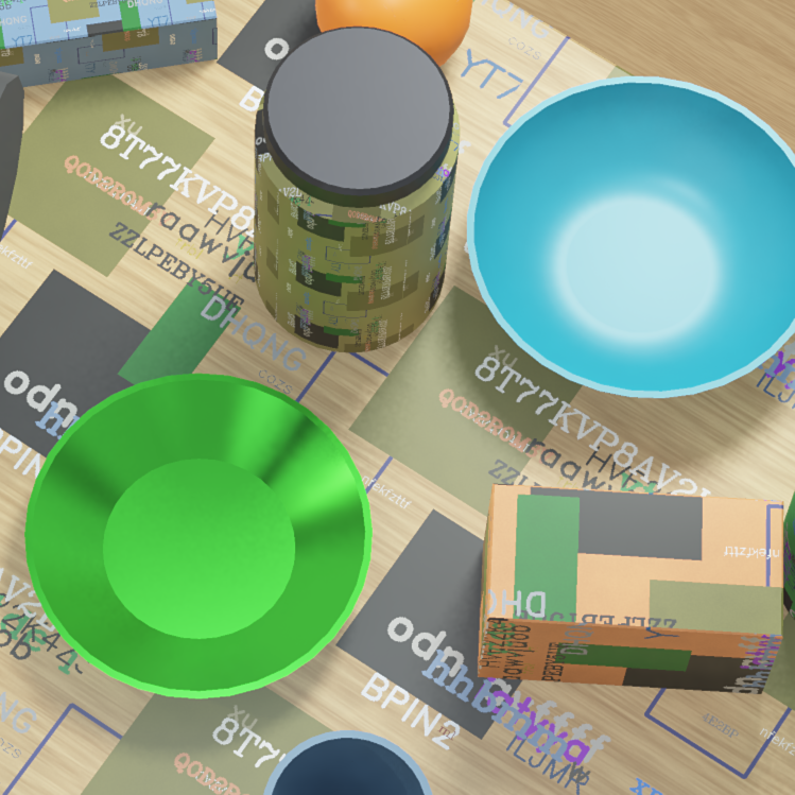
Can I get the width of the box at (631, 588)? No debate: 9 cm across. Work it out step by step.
True size ≈ 9.0 cm (given)
Answer: 9.0 cm
